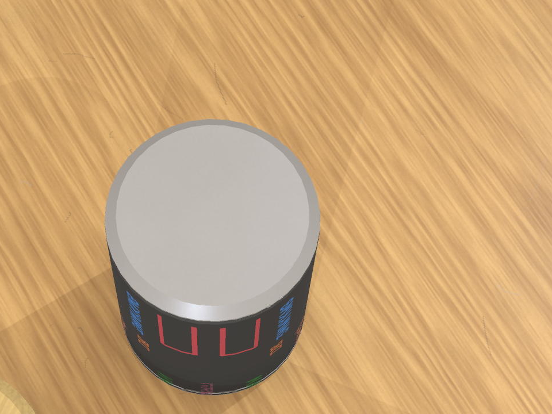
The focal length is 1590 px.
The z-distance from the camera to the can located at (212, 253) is 21.1 inches.
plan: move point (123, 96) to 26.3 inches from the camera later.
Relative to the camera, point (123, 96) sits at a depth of 26.6 inches.
